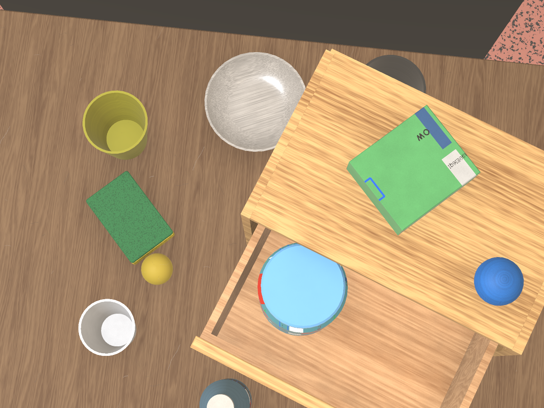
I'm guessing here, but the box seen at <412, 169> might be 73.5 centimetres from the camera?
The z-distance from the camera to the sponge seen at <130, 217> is 128.9 centimetres.
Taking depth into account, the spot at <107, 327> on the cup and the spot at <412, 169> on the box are 58 centimetres apart.
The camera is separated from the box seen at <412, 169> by 87.2 centimetres.
